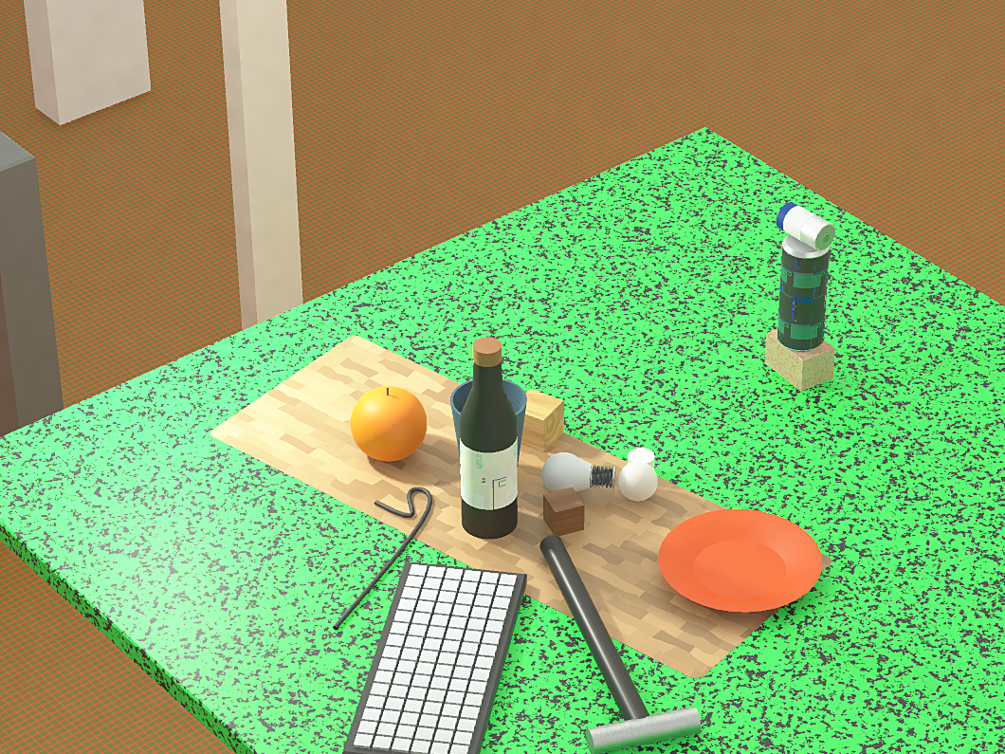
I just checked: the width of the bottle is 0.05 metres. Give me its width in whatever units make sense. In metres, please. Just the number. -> 0.05
